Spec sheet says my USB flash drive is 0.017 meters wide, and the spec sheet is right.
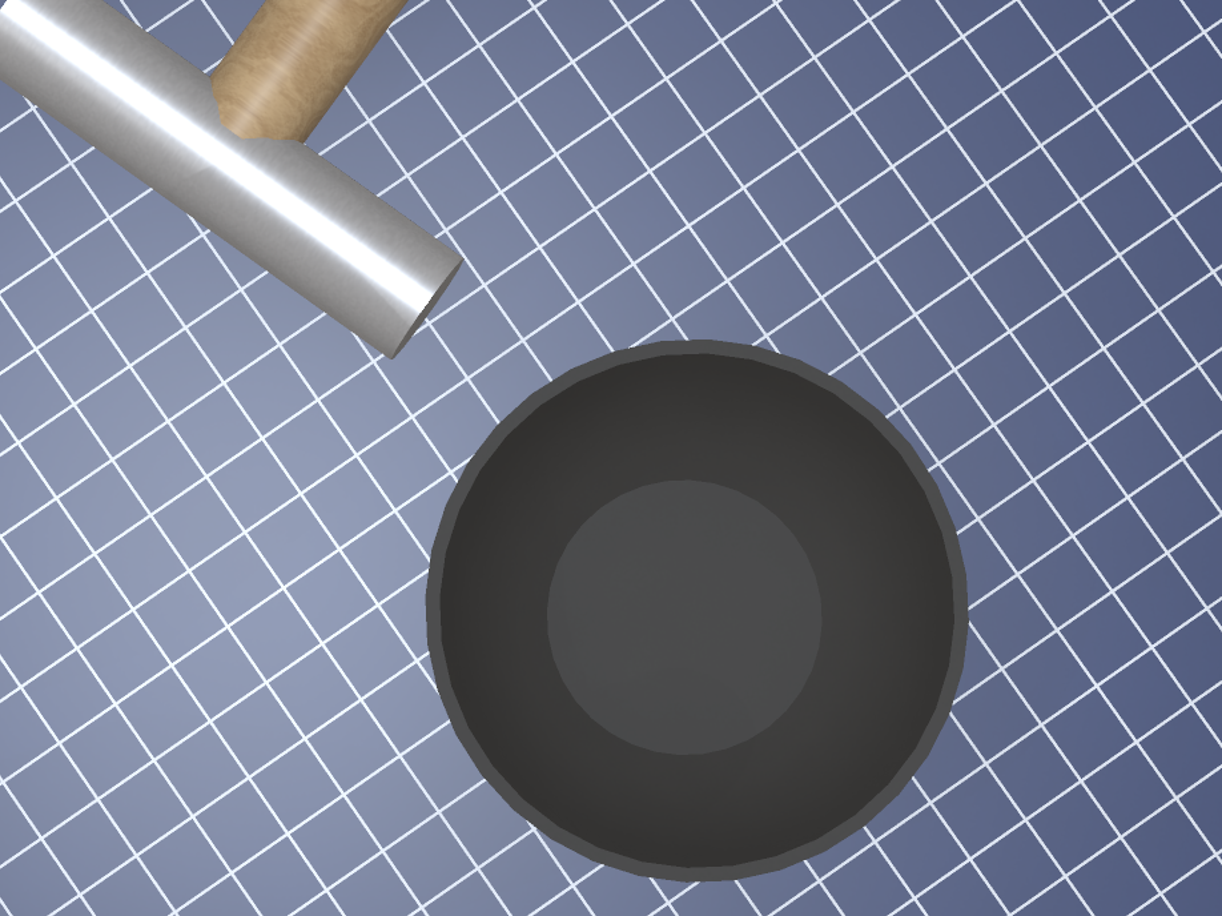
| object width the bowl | 0.112 meters. |
